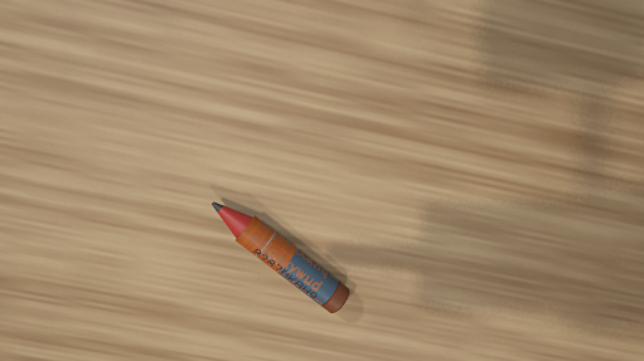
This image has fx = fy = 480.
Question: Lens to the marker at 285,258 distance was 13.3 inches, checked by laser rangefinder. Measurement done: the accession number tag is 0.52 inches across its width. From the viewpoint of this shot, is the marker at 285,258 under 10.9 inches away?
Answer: Nope

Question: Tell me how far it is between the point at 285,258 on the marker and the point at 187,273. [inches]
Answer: 3.3 inches

